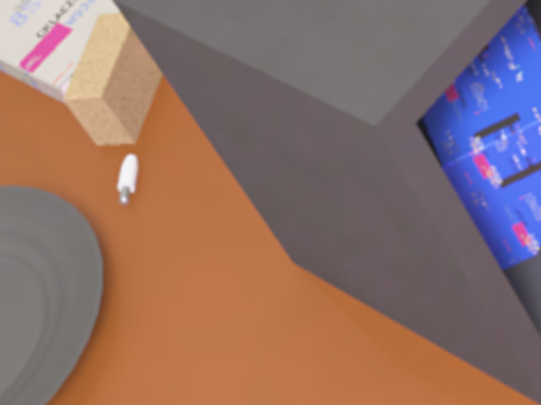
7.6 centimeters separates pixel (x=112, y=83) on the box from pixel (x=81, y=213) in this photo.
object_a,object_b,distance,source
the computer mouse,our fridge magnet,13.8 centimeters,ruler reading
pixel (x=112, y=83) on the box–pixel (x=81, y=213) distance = 7.6 centimeters
